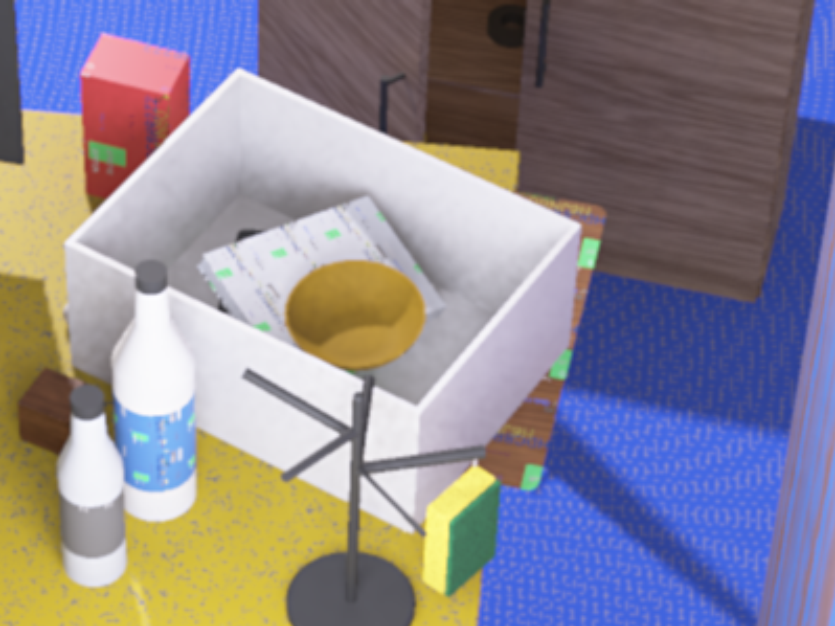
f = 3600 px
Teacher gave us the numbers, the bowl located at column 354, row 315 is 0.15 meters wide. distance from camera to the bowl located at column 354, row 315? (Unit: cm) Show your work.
Actual size ≈ 15.0 cm (from the question)
Edge pixels: (285, 315), (425, 315)
Size in the image = 425 - 285 = 140 px
Distance from the camera = focal length × actual size / size in the image = 3600 × 15.0 / 140 = 385.7 cm
